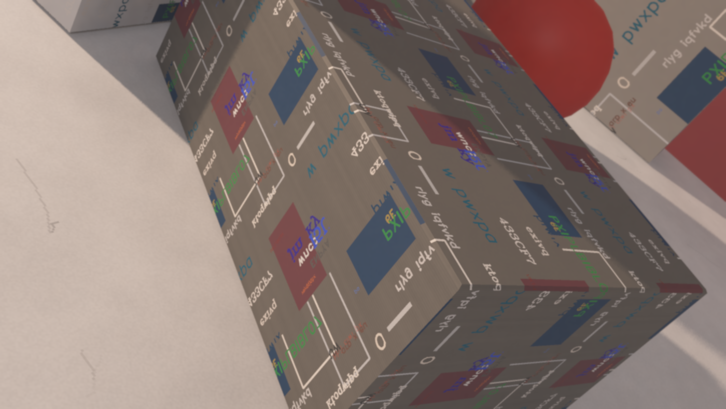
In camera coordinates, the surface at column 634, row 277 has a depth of 18.7 cm.
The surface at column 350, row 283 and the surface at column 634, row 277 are 7.5 cm apart.
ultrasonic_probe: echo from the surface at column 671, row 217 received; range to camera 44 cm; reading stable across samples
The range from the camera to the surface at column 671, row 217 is 44 cm.
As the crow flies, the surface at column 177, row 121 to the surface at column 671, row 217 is 31.9 cm.
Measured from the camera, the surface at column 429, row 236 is 14.9 cm away.
